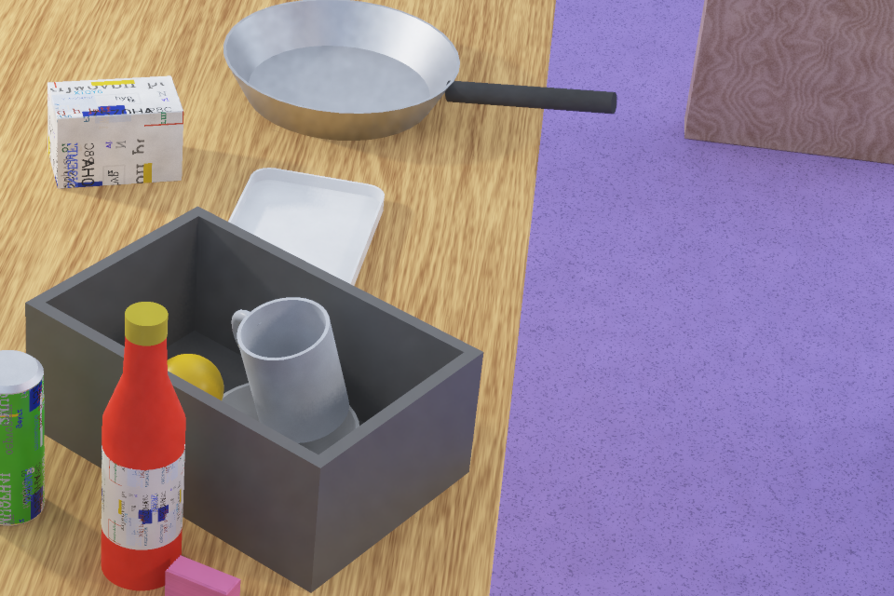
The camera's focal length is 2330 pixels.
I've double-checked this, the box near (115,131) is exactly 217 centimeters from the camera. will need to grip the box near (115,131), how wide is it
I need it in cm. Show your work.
Depth ≈ 217.0 cm (given)
Opposite edges: (47, 135), (182, 128)
Apparent size = sqrt((182 - 47)^2 + (135 - 128)^2) = 135 px
True size = depth * apparent size / focal length = 217.0 * 135 / 2330 = 12.6 cm
